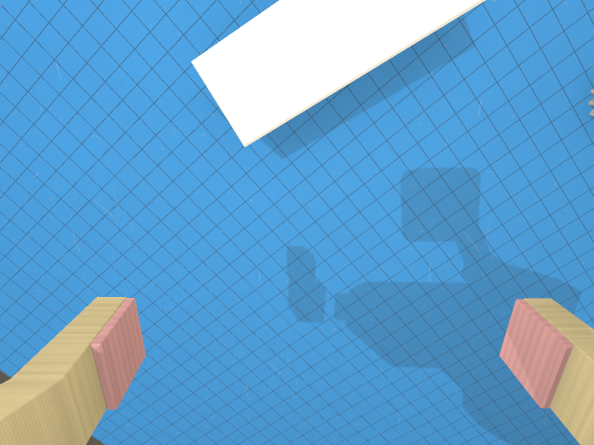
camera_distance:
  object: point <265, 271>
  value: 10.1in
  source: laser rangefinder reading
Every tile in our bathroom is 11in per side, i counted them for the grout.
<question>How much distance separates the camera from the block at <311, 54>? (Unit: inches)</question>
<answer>6.3in</answer>
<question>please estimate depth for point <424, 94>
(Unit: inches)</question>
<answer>8.3in</answer>
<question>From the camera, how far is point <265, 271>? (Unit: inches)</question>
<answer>10.1in</answer>
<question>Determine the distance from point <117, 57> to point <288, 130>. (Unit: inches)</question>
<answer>4.4in</answer>
